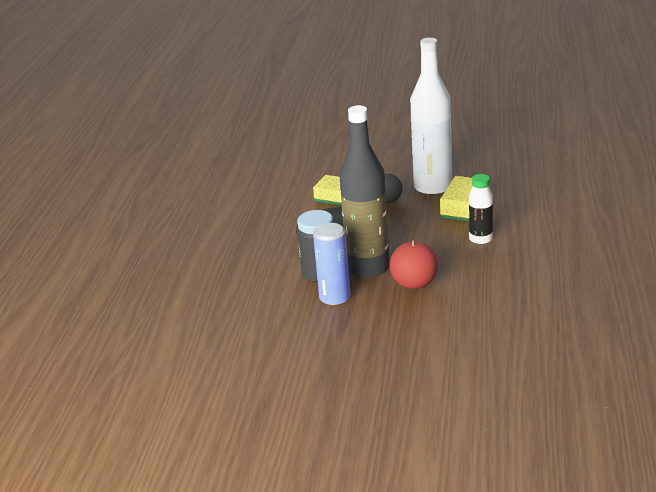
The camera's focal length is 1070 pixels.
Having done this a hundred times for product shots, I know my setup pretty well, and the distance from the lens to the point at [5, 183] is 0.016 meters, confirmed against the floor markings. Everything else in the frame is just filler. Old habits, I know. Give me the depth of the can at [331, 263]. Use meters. I'd say 1.74 meters.
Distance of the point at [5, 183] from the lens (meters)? 0.016 meters can't be right. It looks like about 2.27 meters.
